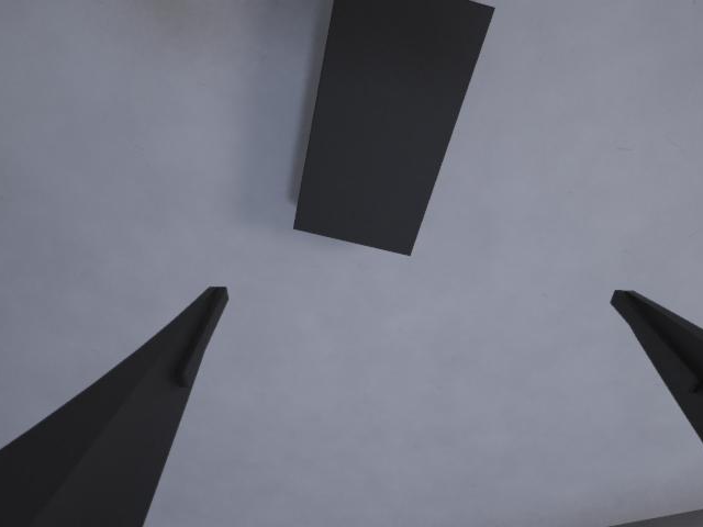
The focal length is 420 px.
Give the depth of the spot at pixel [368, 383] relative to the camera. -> 36.9 cm.
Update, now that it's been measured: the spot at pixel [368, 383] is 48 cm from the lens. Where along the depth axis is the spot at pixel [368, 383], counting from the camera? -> 48 cm.
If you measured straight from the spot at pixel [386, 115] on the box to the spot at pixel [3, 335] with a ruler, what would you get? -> 49 cm.
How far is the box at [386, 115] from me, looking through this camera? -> 29.6 cm.
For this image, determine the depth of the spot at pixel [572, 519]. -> 58.6 cm.
